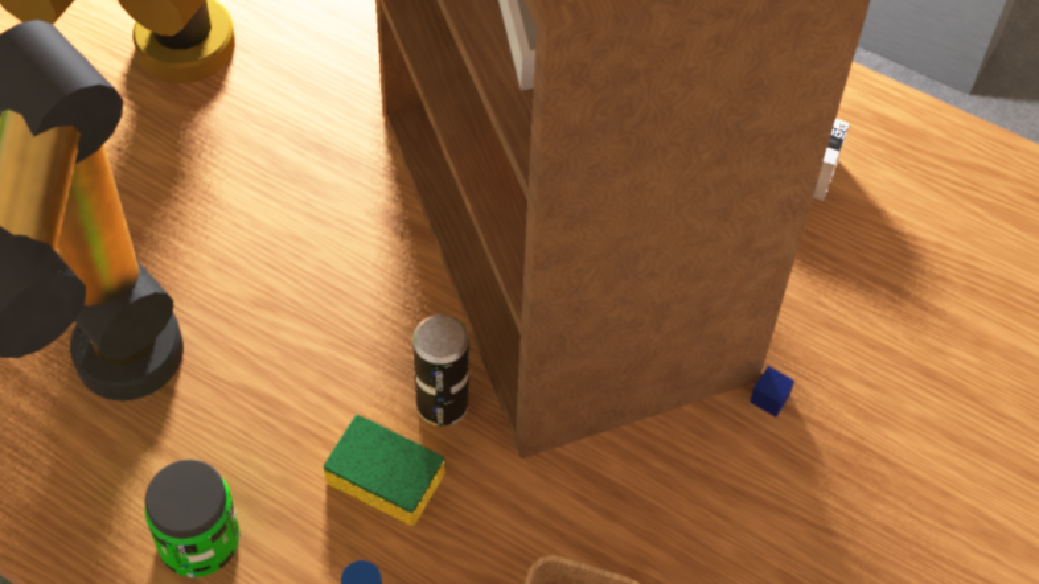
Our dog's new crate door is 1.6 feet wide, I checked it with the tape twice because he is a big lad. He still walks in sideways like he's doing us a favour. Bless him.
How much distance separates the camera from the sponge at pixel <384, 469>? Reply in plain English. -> In camera coordinates, the sponge at pixel <384, 469> has a depth of 5 feet.
